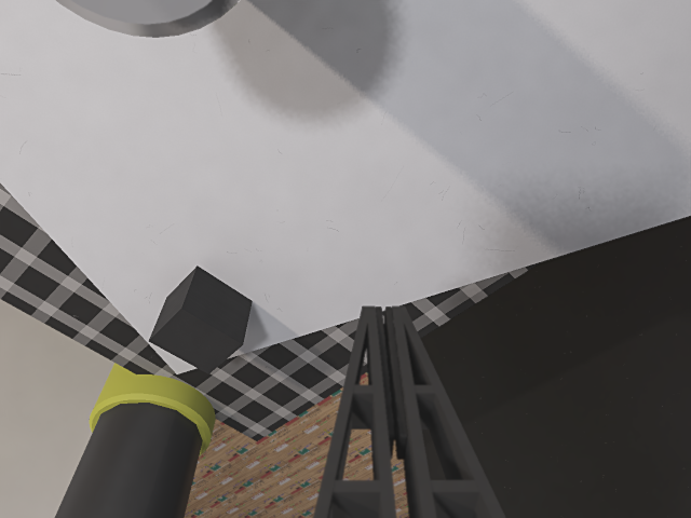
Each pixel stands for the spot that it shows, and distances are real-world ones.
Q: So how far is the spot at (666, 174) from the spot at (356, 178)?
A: roughly 16.9 centimeters
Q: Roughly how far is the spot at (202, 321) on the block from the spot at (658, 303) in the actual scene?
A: roughly 46.5 centimeters
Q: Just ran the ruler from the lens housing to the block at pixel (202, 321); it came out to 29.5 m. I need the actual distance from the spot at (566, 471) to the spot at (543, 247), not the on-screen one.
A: roughly 29.2 centimeters
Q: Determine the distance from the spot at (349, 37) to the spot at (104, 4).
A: roughly 14 centimeters
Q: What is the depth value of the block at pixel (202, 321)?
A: That 29.5 m doesn't fit this picture. I'd estimate 29.5 centimeters.
